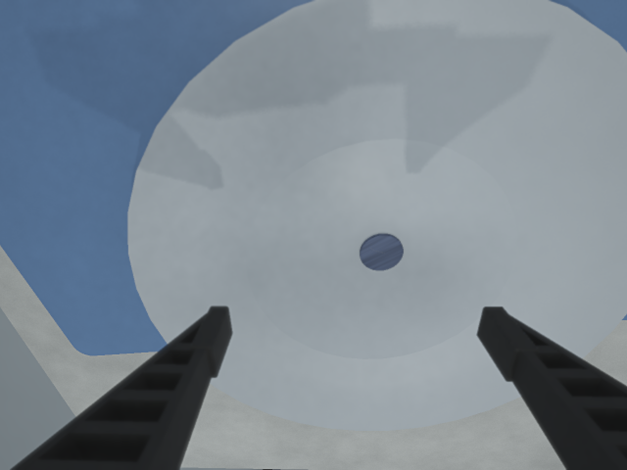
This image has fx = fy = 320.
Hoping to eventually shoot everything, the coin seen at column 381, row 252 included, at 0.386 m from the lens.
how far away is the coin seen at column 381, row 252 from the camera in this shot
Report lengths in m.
It's 0.179 m away.
